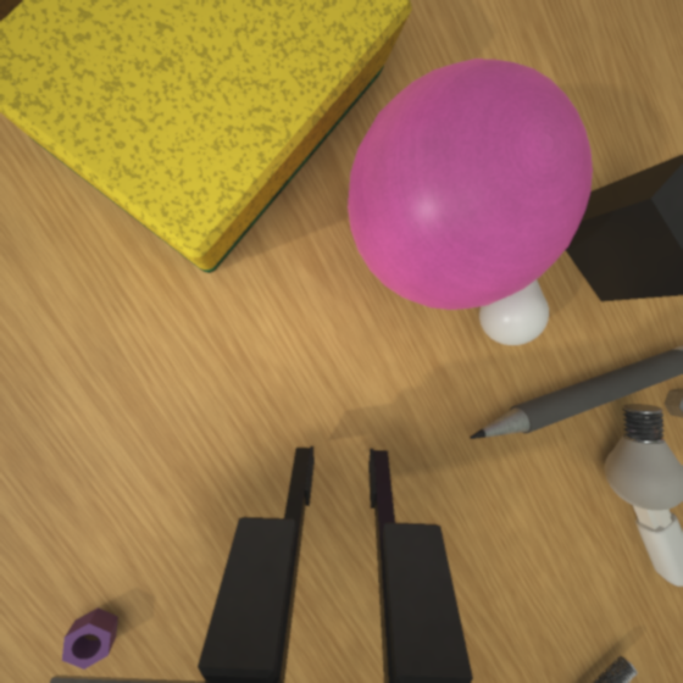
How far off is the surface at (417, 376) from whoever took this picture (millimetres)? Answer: 141
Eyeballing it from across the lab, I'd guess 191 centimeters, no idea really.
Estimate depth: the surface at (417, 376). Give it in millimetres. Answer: 141
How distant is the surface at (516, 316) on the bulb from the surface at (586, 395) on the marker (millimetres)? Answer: 57
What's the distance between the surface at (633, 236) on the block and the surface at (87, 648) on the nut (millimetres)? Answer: 238
